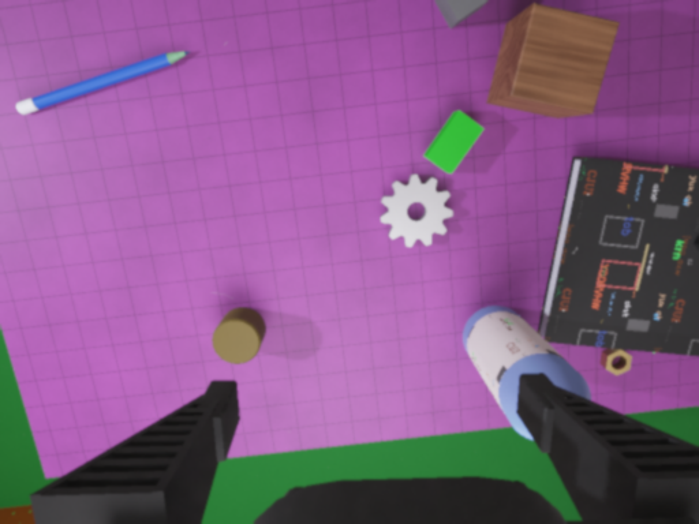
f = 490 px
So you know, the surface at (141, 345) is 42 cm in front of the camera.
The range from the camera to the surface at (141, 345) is 42 cm.
